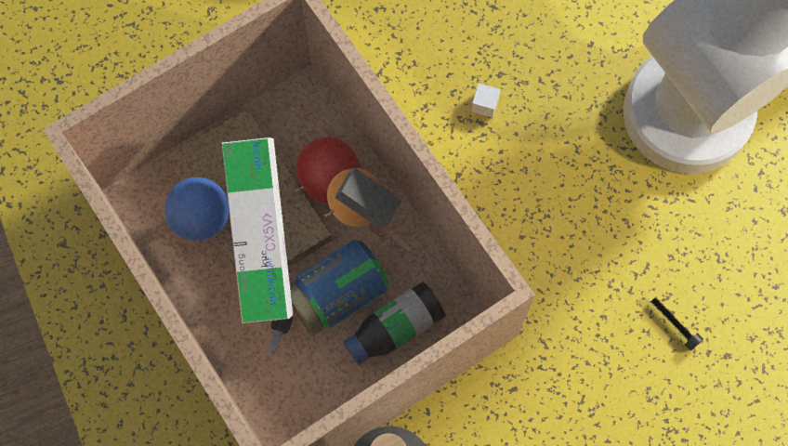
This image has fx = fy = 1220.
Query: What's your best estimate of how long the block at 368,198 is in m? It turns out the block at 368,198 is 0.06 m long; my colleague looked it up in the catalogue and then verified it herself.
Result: 0.06 m
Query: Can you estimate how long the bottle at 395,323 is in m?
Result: approx. 0.11 m
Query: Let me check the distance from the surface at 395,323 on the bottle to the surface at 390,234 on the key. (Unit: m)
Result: approx. 0.12 m
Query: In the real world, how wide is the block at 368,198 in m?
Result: approx. 0.04 m
